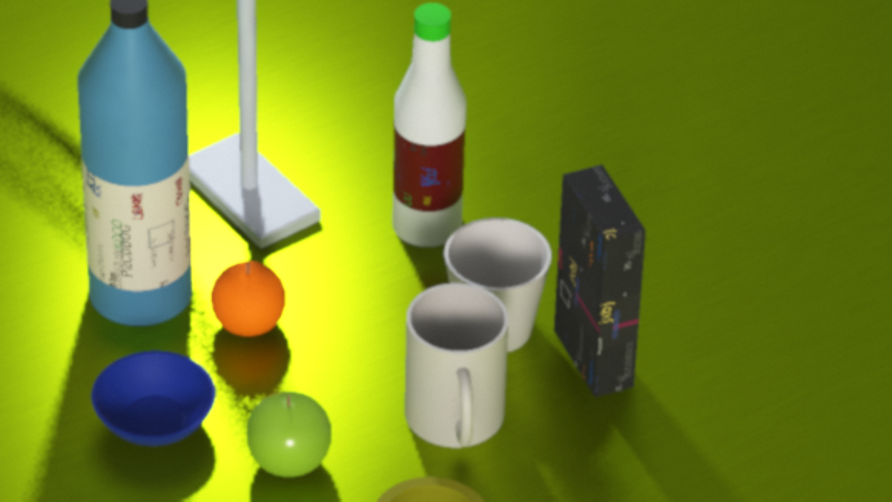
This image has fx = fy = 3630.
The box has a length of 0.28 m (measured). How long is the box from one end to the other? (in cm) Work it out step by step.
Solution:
Real span: about 28.0 cm (from the question)
Answer: 28.0 cm
